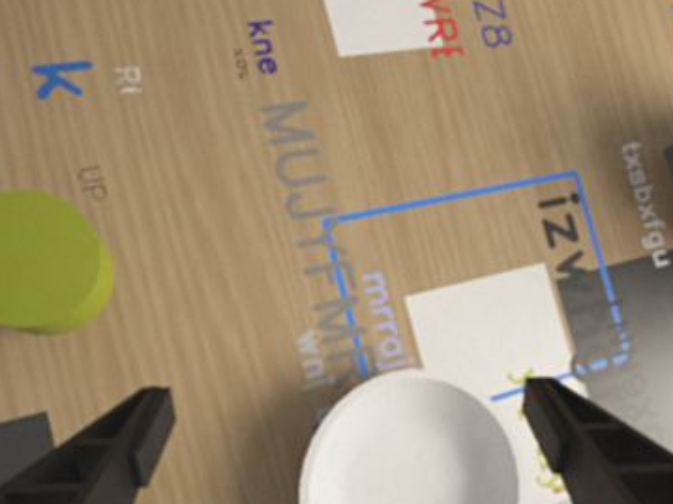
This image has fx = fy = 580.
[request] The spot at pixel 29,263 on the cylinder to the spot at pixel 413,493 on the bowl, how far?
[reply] Roughly 15 cm.
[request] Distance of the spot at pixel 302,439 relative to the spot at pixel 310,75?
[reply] Somewhere around 14 cm.
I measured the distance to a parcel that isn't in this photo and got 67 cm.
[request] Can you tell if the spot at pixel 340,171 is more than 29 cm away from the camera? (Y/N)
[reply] N
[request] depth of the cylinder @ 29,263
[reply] Roughly 17 cm.
